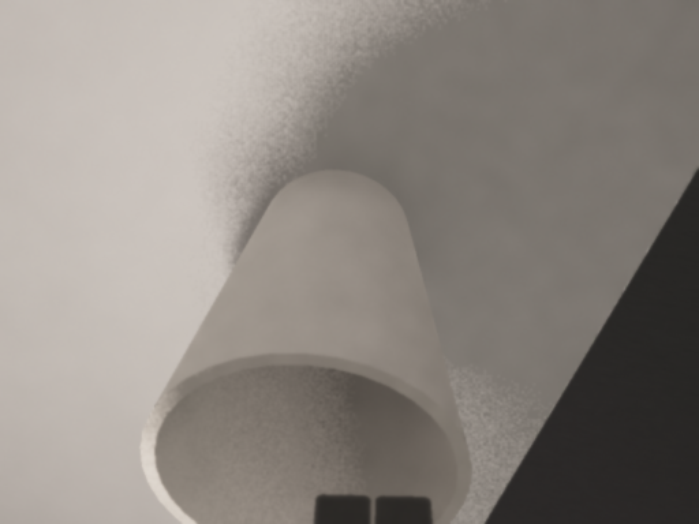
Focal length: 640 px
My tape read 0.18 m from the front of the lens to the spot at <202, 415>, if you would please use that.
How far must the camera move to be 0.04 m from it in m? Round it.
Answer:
0.14 m
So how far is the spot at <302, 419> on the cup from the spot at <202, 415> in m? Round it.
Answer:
0.04 m
